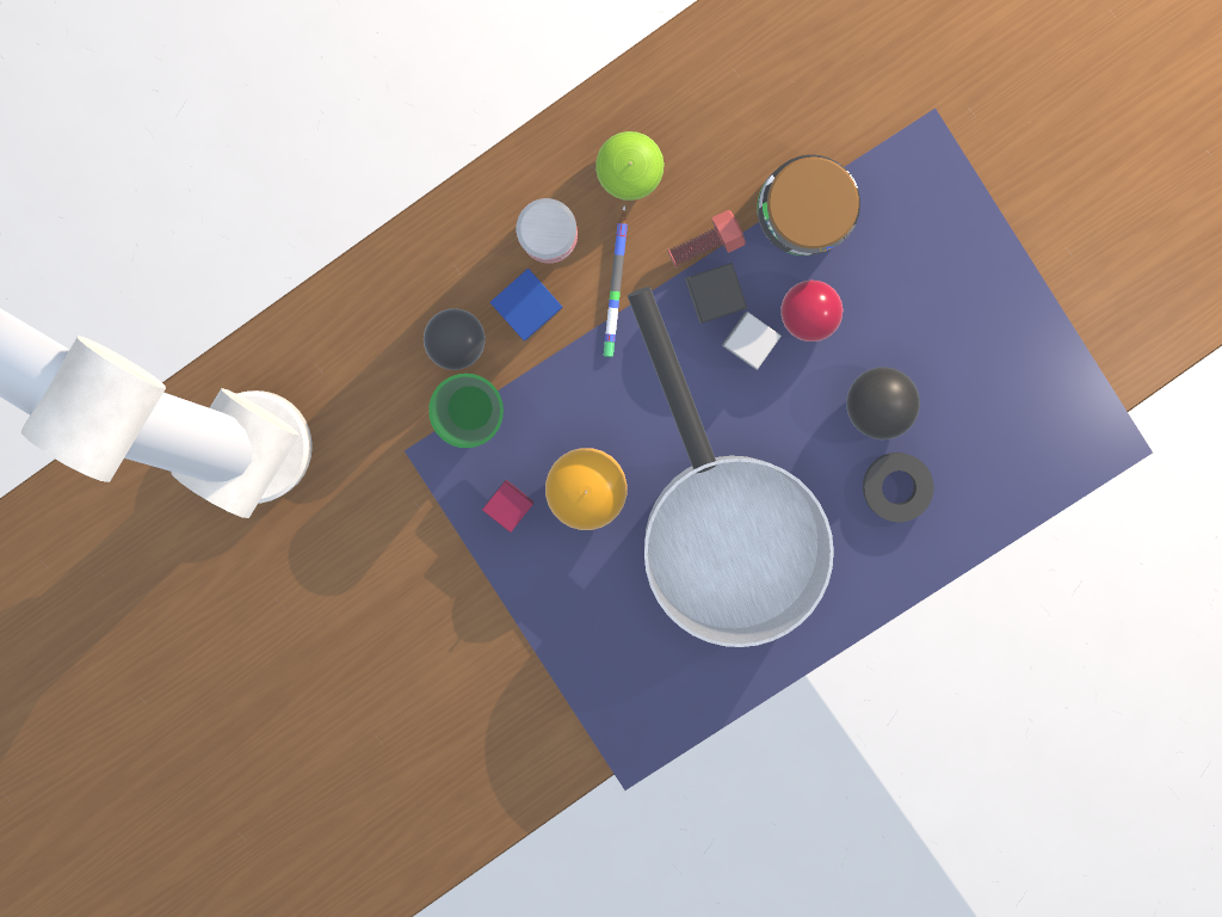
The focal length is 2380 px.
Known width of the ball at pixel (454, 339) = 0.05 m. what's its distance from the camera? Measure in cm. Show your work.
Real span = 5.0 cm (given)
Endpoints: (432, 317), (475, 360)
Span in the image = sqrt((475 - 432)**2 + (360 - 317)**2) = 61 px
Depth = focal length * real span / span in the image = 2380 * 5.0 / 61 = 195.1 cm
